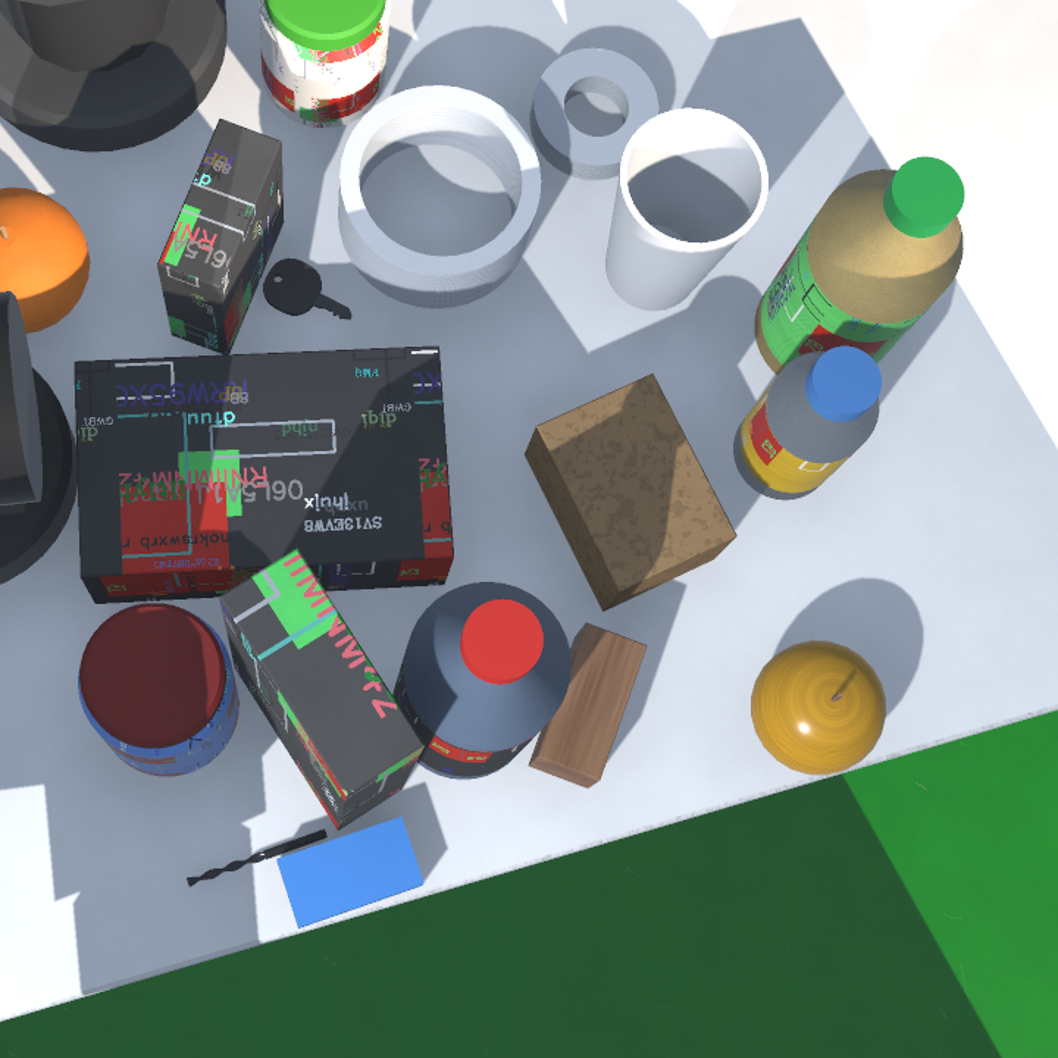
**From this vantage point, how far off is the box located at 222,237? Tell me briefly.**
Roughly 862 millimetres.

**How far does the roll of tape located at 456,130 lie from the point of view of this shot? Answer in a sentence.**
The camera is 965 millimetres from the roll of tape located at 456,130.

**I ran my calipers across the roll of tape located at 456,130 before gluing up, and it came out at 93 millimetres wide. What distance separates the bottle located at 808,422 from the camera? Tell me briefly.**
Depth: 873 millimetres.

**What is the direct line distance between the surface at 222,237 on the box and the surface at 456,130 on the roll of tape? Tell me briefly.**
Straight line: 159 millimetres.

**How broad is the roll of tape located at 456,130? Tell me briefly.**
93 millimetres

